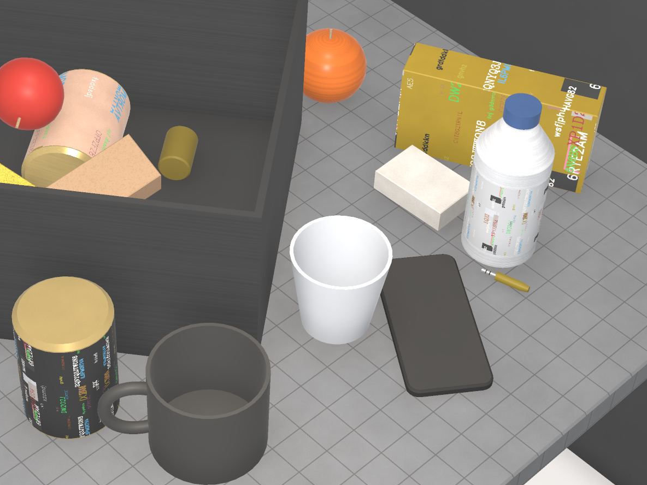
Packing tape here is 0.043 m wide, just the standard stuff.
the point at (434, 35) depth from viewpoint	1.58 m
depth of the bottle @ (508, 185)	1.3 m
